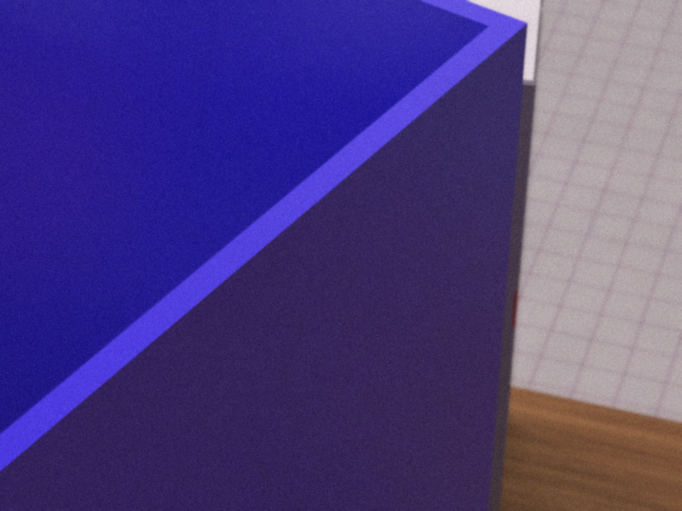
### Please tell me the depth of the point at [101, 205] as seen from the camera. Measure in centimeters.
roughly 57.7cm

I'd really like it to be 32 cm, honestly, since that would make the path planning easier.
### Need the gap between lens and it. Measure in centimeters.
roughly 57.7cm

